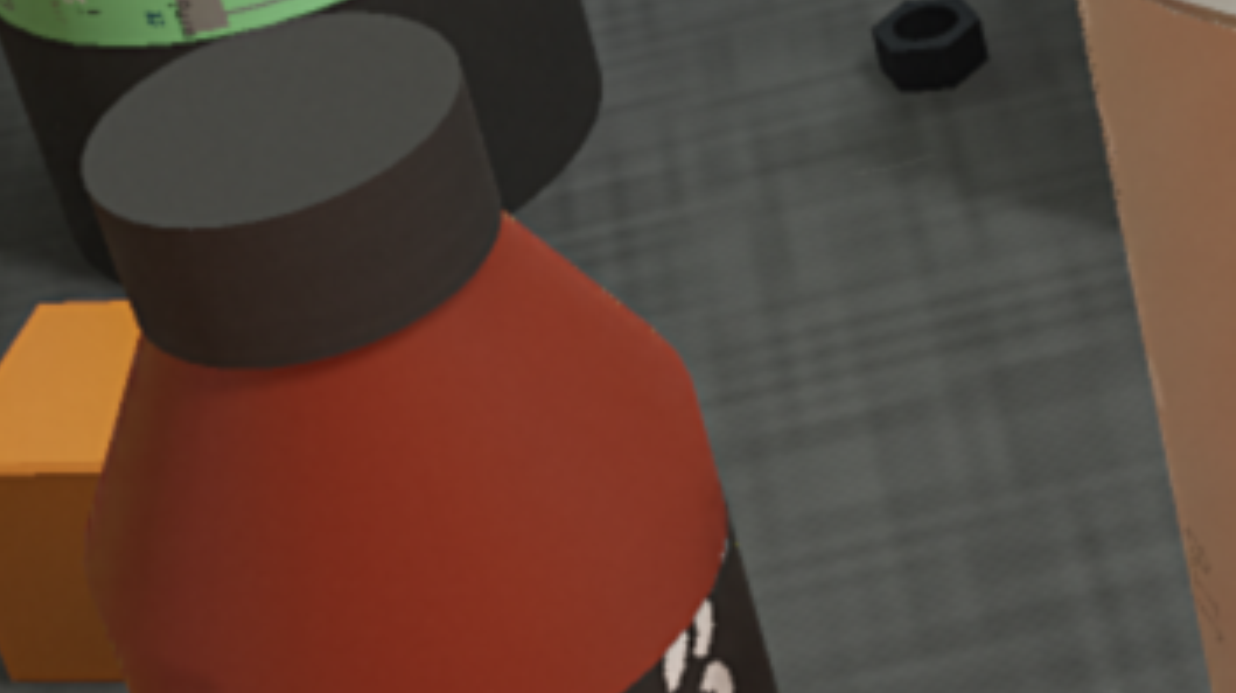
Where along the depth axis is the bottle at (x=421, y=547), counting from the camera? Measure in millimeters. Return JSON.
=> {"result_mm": 276}
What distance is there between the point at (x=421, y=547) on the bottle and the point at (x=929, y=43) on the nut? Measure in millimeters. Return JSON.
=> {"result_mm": 213}
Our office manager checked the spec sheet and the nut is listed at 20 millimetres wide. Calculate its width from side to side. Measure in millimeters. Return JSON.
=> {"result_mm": 20}
